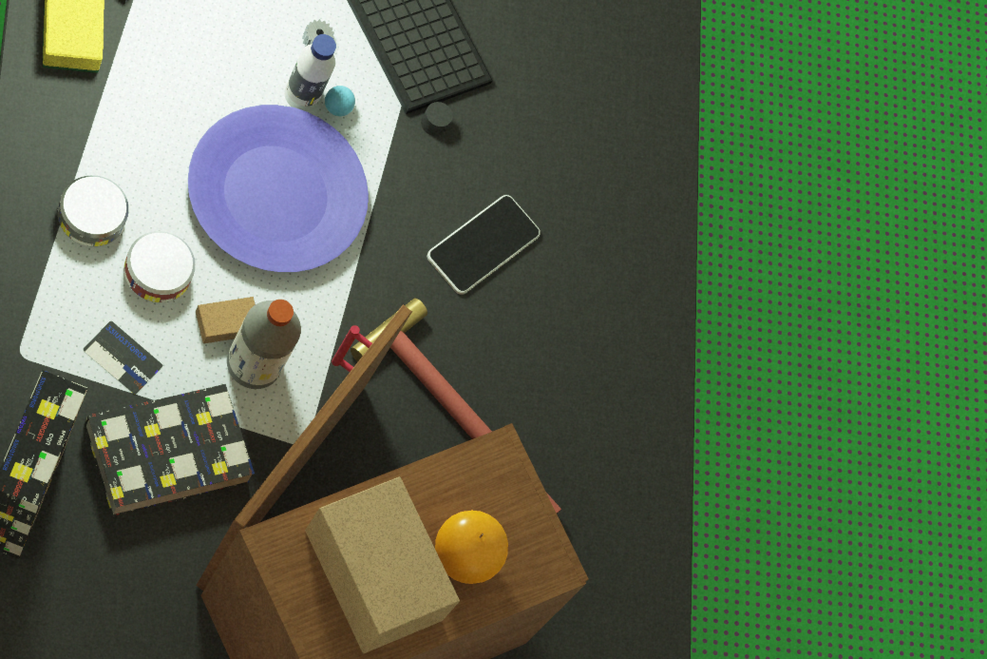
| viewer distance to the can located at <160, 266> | 352 cm |
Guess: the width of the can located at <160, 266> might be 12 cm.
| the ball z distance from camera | 366 cm |
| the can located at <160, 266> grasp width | 8 cm |
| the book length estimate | 18 cm |
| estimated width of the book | 13 cm |
